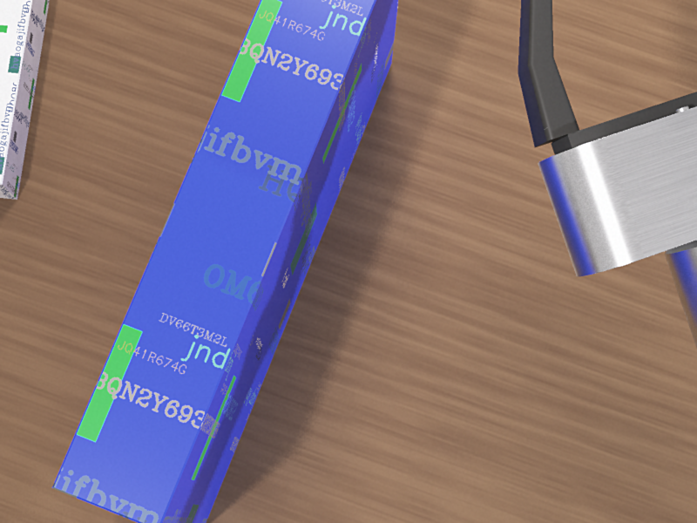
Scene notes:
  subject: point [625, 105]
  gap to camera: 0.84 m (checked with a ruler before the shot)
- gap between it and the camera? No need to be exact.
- 0.84 m
